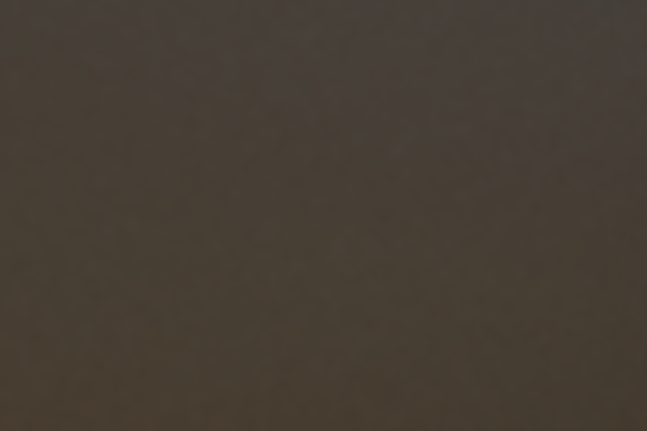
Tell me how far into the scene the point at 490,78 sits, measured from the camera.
approximately 11.7 centimeters
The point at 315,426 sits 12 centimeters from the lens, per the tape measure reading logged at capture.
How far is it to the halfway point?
6 centimeters
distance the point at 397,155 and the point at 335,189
approximately 0.6 centimeters
